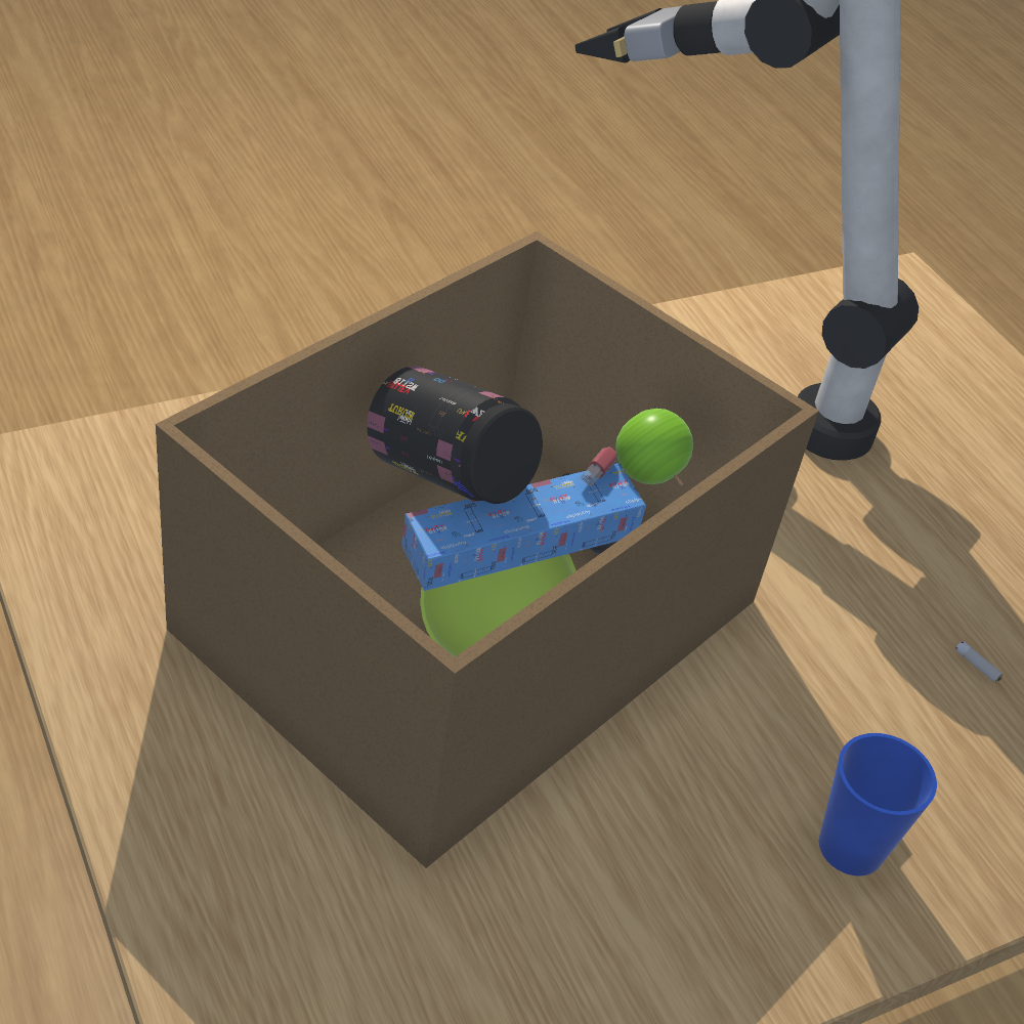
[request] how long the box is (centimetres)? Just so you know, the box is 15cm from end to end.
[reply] I'll go with the given 15cm.
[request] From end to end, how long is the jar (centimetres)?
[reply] 11.1cm.
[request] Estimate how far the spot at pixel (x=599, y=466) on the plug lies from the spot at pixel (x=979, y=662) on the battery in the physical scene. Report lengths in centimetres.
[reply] Straight line: 29.9cm.
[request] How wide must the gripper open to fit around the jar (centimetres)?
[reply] 6.3cm wide.
